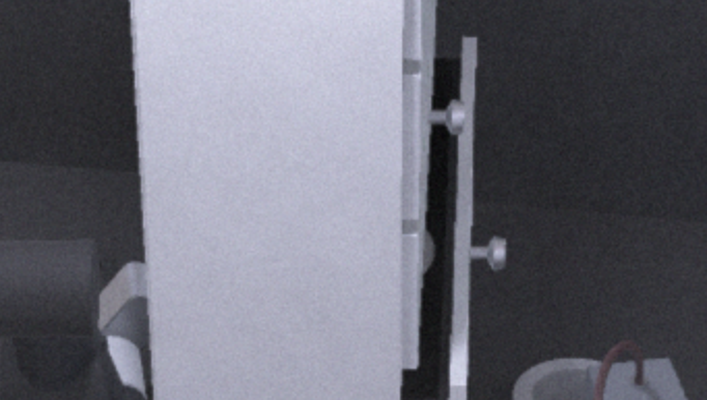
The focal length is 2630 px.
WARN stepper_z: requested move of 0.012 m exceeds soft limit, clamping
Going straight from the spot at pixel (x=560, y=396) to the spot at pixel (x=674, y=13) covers 0.4 m.
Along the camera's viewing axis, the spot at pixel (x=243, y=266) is 1.8 m out.
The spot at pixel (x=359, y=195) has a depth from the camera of 1.8 m.
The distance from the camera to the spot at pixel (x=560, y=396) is 2.3 m.
